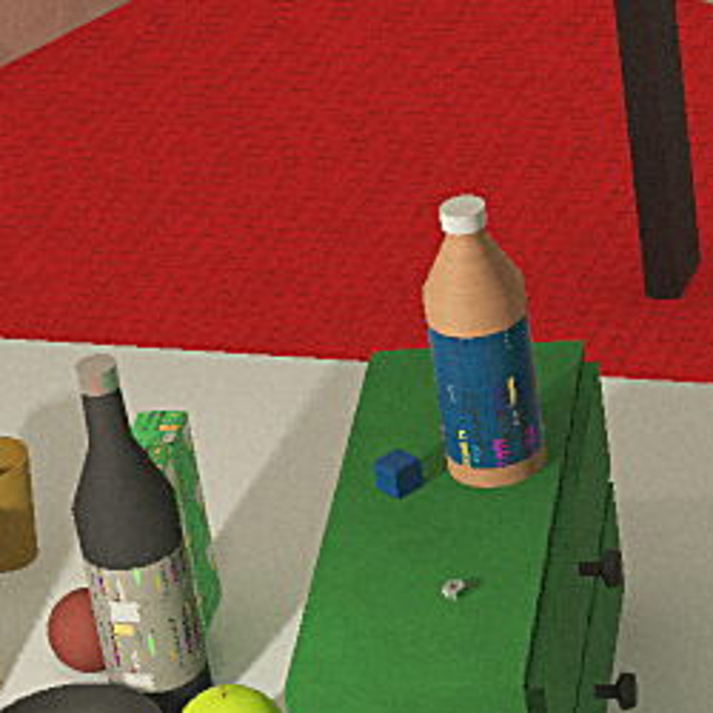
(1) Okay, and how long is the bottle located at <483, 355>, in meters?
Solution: 0.21 meters.
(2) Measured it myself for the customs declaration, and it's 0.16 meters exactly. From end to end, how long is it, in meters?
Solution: 0.16 meters.
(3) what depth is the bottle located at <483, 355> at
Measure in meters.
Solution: 1.96 meters.
